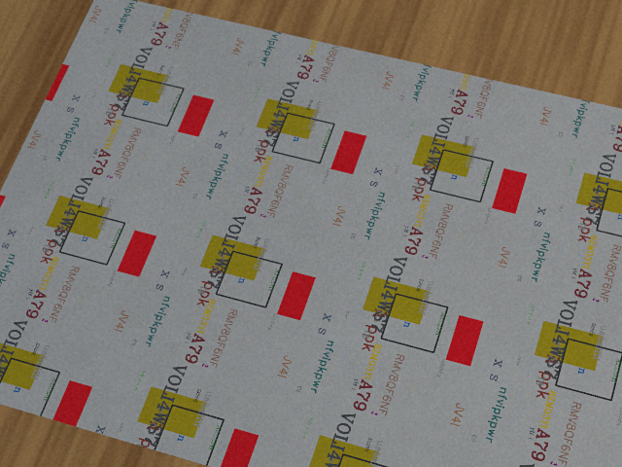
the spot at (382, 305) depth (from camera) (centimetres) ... 57.4
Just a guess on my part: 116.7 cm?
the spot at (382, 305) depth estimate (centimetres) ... 57.4
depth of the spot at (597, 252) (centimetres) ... 57.7
